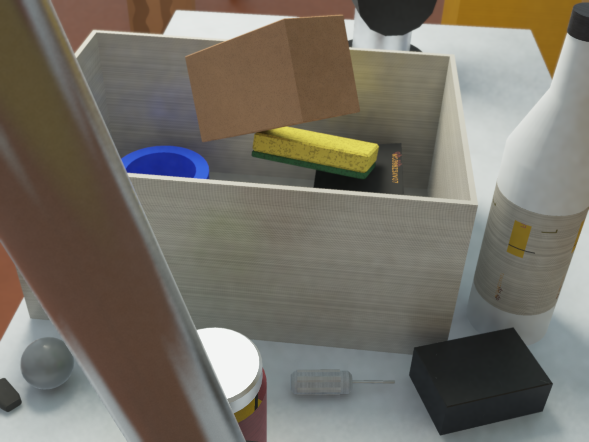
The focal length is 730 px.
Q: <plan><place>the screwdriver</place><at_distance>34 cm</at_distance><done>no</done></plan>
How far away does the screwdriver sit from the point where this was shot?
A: ~60.2 cm
